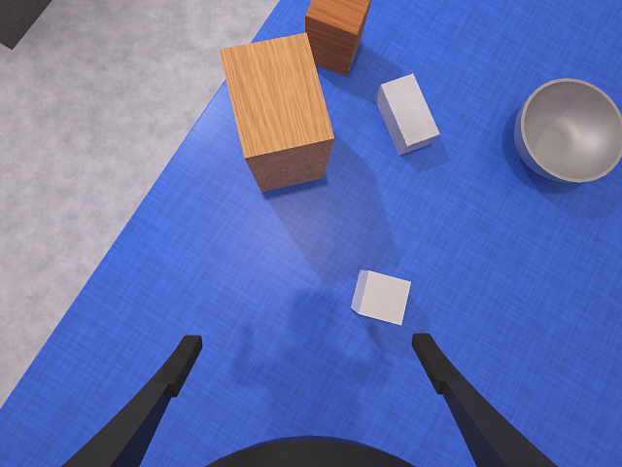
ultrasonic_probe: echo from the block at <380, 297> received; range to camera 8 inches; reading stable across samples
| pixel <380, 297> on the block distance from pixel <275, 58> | 6 inches |
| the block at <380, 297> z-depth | 8 inches |
